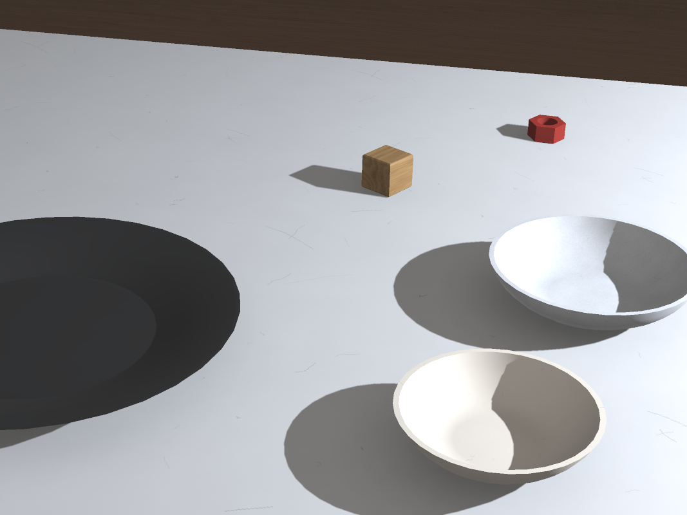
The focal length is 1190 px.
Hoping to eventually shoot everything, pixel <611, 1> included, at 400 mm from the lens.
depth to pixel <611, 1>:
4442 mm
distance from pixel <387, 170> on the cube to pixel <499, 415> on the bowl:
273 mm
